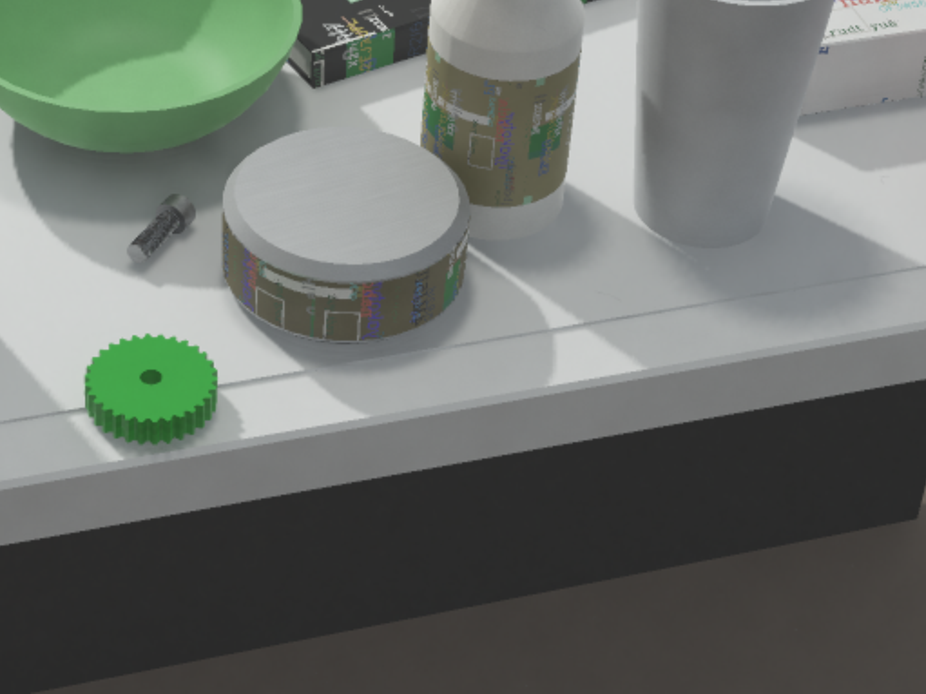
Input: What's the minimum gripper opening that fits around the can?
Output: The true width of the can is 8.2 cm.
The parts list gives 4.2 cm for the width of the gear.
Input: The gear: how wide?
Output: The gear measures 4.2 cm across.
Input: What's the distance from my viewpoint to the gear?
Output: The camera sees the gear at a depth of 83.3 cm.
